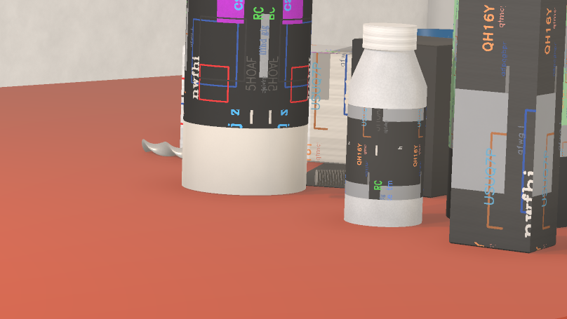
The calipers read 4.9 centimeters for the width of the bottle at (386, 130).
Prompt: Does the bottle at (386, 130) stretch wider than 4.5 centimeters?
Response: yes

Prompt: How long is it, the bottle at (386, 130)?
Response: 12.7 centimeters.

